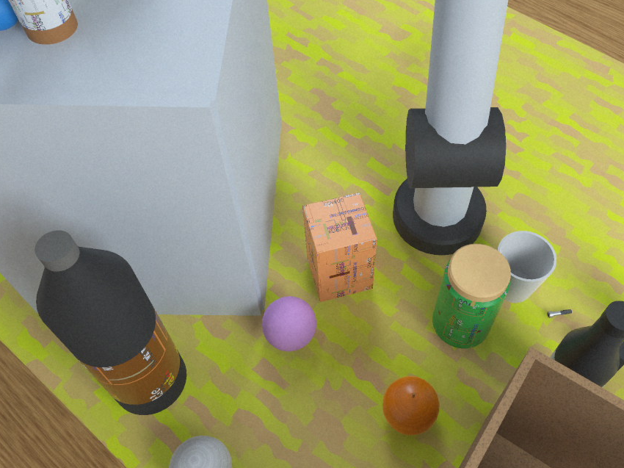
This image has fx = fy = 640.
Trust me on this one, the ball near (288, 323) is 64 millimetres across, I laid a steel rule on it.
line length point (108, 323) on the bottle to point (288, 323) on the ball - 236 millimetres
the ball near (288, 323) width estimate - 64 millimetres
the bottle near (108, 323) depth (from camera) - 568 millimetres
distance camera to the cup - 851 millimetres
